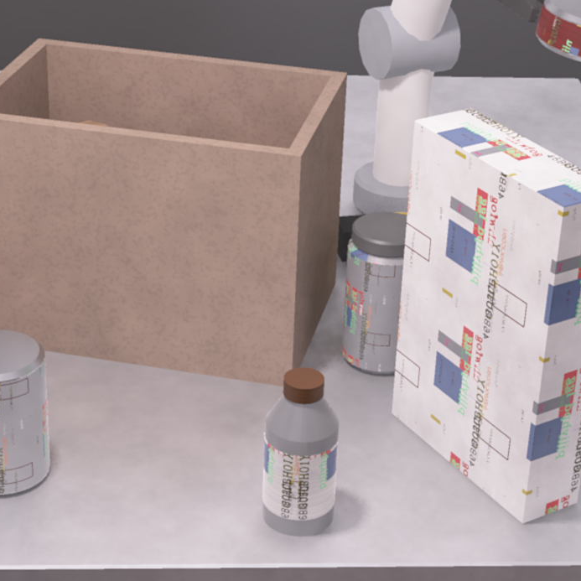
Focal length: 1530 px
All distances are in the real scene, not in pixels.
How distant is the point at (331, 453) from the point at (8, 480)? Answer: 25.1 centimetres
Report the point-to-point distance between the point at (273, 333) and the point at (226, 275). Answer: 6.6 centimetres
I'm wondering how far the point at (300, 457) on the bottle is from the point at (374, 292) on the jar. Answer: 24.1 centimetres
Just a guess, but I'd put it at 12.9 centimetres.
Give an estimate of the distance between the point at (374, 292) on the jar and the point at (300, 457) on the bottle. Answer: 24.1 centimetres
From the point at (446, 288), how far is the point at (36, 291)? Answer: 38 centimetres
